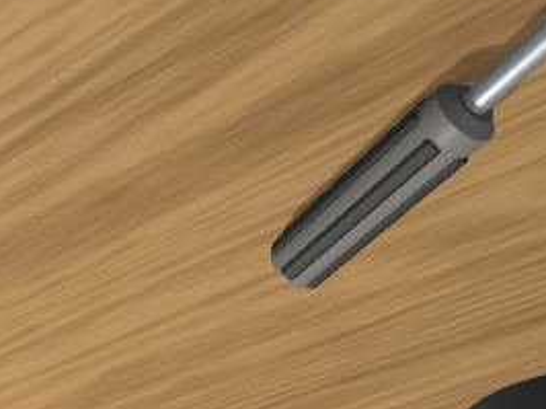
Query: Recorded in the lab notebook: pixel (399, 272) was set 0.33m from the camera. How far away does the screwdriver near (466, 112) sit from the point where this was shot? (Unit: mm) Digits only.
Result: 235
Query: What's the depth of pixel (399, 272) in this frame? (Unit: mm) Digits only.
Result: 330
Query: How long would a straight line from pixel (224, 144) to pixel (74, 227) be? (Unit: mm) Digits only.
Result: 63
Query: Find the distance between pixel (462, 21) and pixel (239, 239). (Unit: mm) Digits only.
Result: 113
